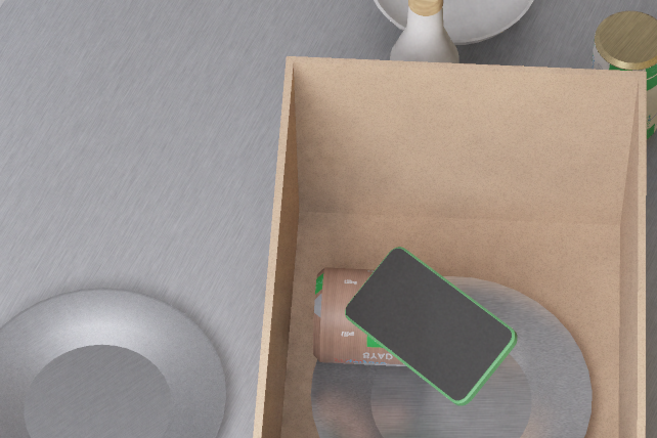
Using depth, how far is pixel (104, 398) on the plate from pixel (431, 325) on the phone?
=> 0.31 m
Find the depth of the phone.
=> 2.37 m
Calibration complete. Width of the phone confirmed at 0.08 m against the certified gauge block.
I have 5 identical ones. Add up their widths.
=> 0.4 m
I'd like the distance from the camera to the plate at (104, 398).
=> 2.64 m
